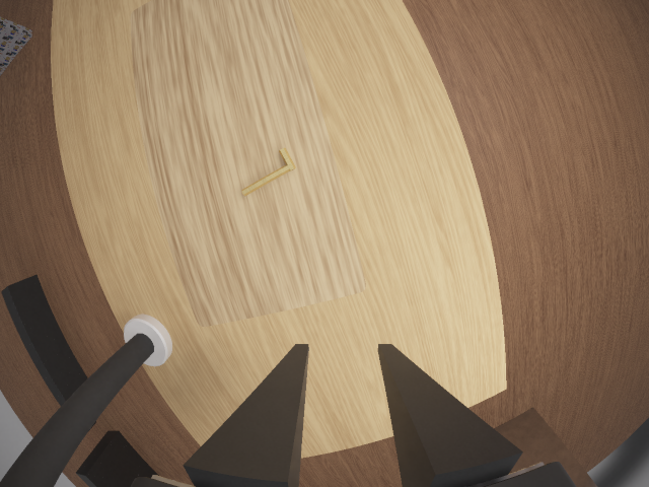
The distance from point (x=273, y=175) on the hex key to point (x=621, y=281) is 242.9 centimetres.
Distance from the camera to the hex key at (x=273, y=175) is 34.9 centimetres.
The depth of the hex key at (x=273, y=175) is 34.9 centimetres.
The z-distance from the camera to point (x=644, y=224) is 121.3 centimetres.
